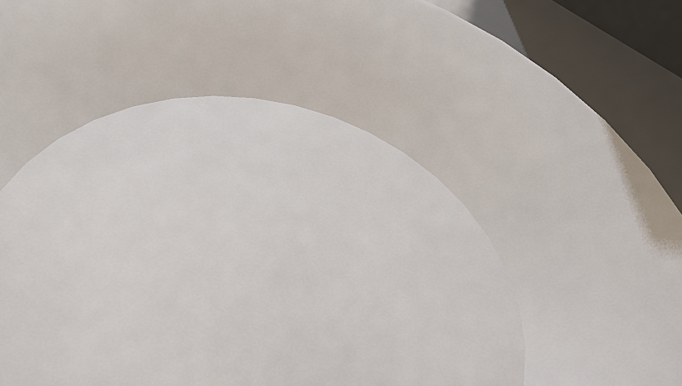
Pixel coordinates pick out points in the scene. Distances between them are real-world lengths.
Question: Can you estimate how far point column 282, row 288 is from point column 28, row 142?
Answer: 81 millimeters

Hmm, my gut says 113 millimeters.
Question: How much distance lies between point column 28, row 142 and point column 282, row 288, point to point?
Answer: 81 millimeters

